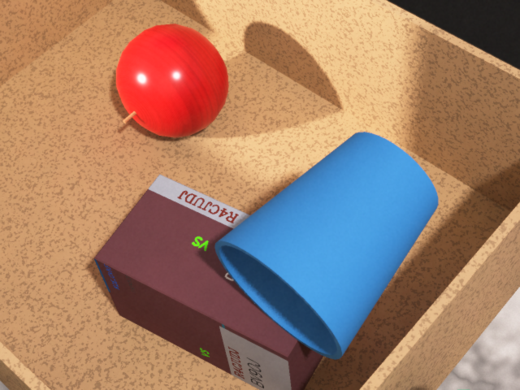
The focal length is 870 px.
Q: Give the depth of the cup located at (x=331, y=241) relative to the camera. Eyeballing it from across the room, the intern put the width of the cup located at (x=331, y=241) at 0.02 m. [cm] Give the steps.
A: Actual span ≈ 6.6 cm
Edge pixels: (288, 186), (387, 284)
Apparent span = √((387 − 288)² + (284 − 186)²) = 139 px
Distance = focal length × actual span / apparent span = 870 × 6.6 / 139 = 41.3 cm
